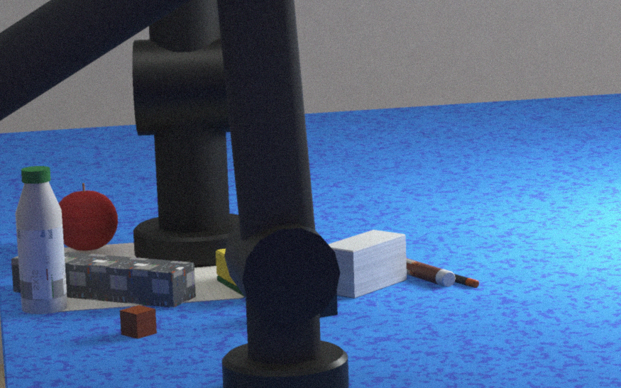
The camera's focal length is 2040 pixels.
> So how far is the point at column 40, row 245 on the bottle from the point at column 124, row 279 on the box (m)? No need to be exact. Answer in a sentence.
The straight-line distance between the point at column 40, row 245 on the bottle and the point at column 124, row 279 on the box is 0.1 meters.
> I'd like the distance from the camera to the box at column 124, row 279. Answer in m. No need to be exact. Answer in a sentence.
The box at column 124, row 279 has a depth from the camera of 2.1 meters.
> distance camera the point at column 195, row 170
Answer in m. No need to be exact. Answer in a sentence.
The distance from the camera to the point at column 195, row 170 is 2.3 meters.
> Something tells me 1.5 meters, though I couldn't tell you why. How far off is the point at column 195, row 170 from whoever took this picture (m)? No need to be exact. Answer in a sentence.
The depth of the point at column 195, row 170 is 2.3 meters.
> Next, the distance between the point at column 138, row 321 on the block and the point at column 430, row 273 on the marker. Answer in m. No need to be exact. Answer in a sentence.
A string stretched from the point at column 138, row 321 on the block to the point at column 430, row 273 on the marker would measure 0.3 meters.
